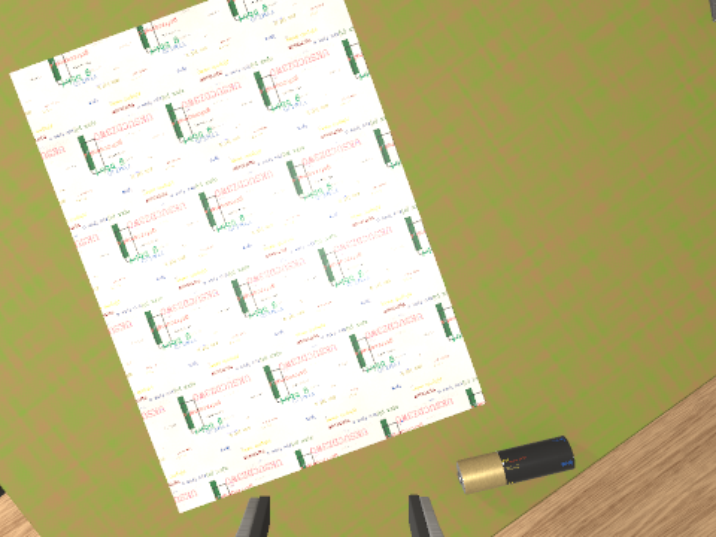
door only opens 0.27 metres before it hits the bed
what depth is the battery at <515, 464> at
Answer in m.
0.4 metres

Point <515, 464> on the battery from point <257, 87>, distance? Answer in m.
0.28 metres

